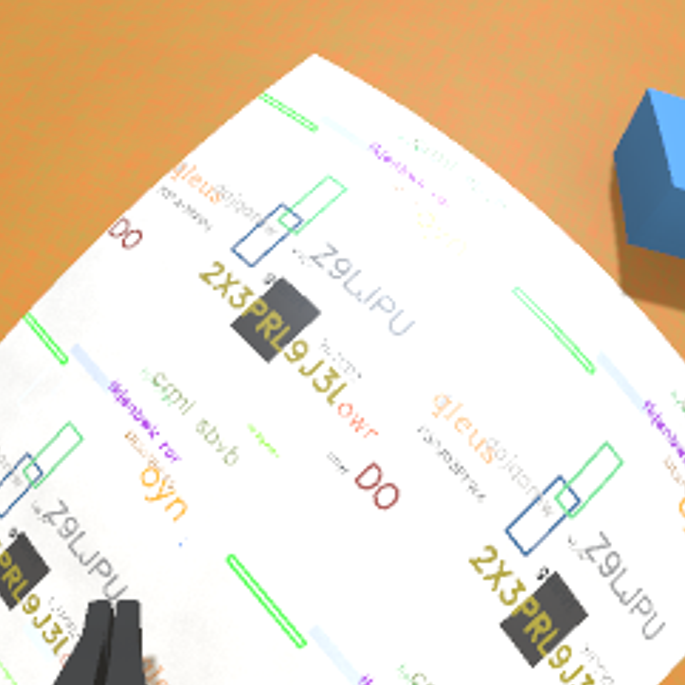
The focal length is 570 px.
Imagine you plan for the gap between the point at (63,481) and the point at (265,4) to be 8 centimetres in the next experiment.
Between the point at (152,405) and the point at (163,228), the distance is 6 centimetres.
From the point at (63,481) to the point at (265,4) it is 19 centimetres.
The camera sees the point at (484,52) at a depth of 19 centimetres.
